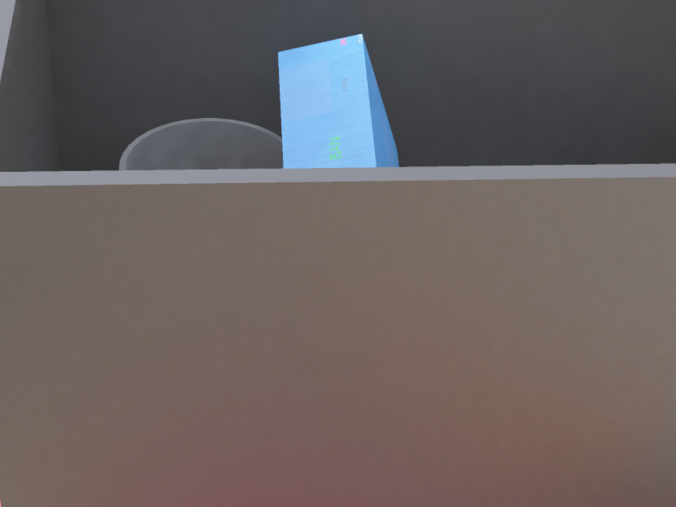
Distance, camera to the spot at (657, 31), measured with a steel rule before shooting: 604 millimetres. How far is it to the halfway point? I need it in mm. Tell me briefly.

That would be 302 millimetres.

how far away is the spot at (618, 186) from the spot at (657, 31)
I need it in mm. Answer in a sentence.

In the real scene, the spot at (657, 31) and the spot at (618, 186) are separated by 239 millimetres, point to point.

